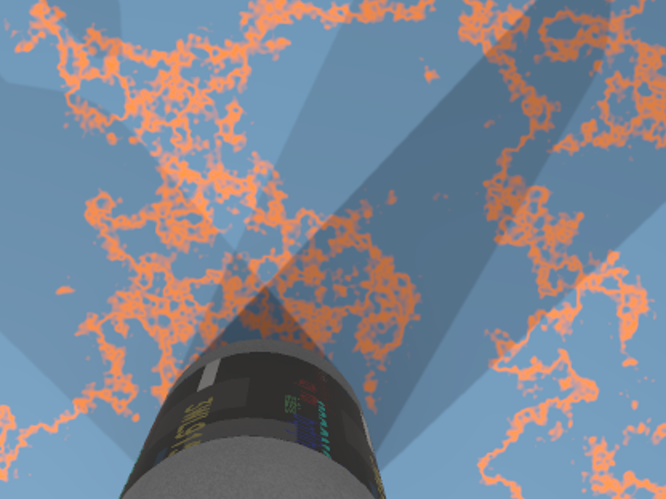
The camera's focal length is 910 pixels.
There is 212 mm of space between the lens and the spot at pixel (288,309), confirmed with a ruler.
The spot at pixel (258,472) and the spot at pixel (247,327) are 81 mm apart.
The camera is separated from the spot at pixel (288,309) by 212 mm.
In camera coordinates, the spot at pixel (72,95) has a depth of 203 mm.
